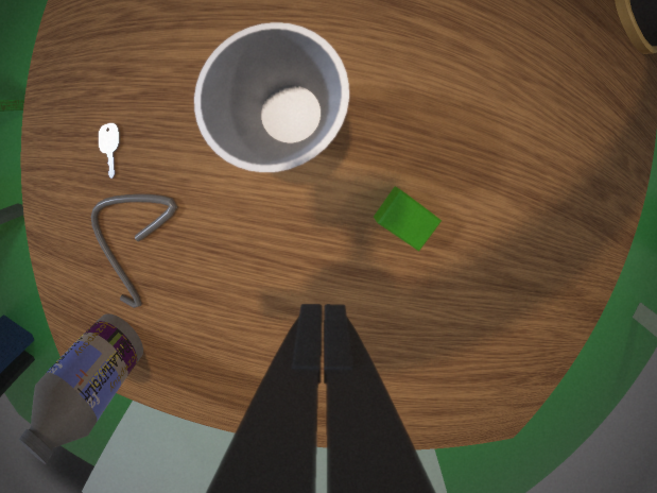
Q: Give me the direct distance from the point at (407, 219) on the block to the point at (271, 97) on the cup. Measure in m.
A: About 0.125 meters, straight-line.
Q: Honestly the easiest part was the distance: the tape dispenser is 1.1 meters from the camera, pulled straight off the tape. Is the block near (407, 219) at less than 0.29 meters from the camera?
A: yes
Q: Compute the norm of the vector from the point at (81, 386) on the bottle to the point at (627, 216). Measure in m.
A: It's about 0.593 meters.
